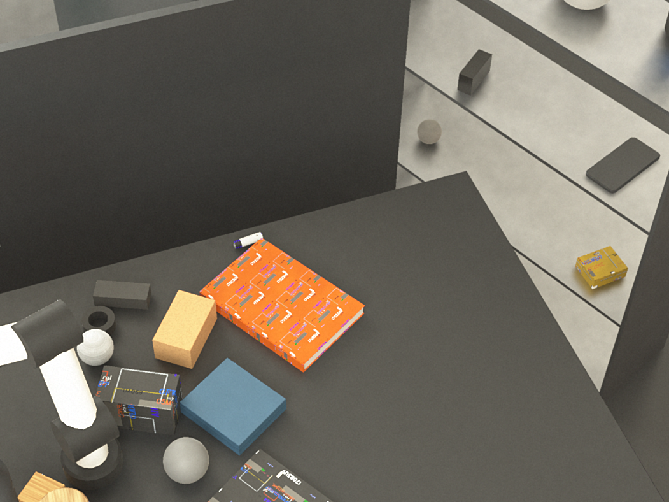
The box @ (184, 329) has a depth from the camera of 2.01m.
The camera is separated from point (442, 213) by 2.24m.
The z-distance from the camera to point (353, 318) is 2.07m.
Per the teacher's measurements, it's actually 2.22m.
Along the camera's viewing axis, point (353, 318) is 2.22m out.
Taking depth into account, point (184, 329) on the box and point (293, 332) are 0.18m apart.
